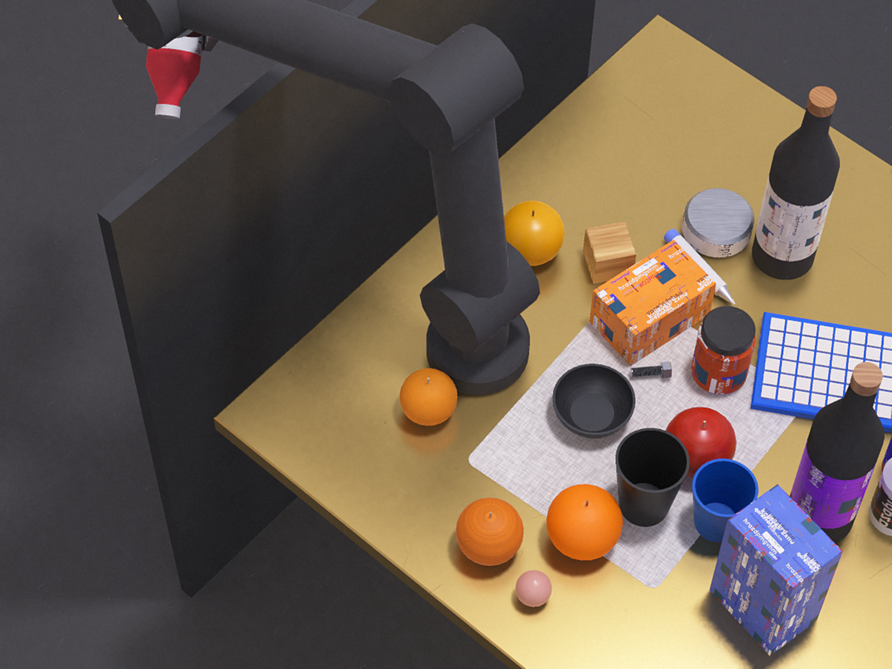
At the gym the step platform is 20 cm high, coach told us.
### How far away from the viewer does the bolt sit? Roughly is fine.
243 cm.

